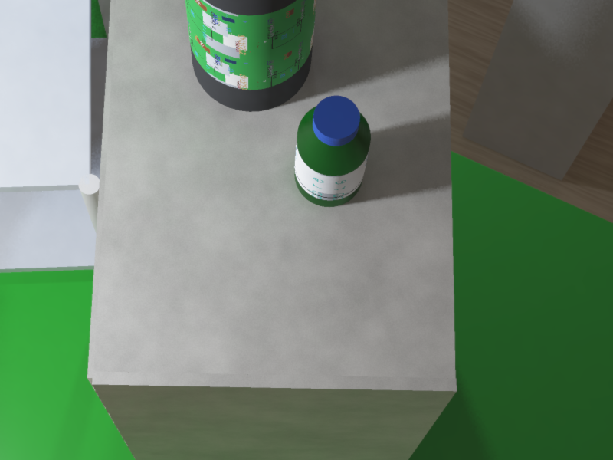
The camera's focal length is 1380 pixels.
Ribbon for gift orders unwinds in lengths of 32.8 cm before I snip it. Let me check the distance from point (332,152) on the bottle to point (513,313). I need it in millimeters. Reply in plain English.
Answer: About 712 mm, straight-line.
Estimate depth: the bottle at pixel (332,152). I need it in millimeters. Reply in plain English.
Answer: 902 mm or so.
